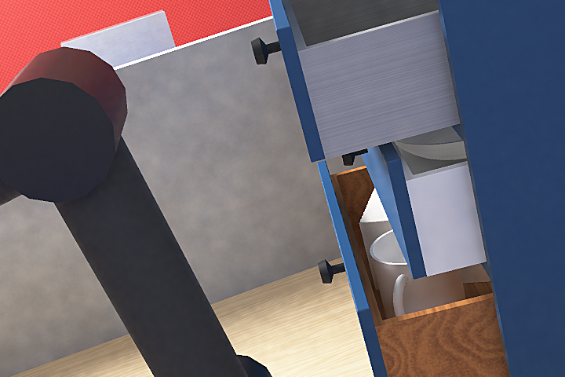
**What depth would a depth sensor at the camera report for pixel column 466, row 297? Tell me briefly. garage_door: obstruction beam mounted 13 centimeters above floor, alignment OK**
Pixel column 466, row 297 is at a depth of 94.9 centimeters.

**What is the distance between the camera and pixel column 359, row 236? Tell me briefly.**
Pixel column 359, row 236 has a depth from the camera of 115 centimeters.

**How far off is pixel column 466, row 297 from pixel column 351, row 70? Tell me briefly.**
The straight-line distance between pixel column 351, row 70 and pixel column 466, row 297 is 36.9 centimeters.

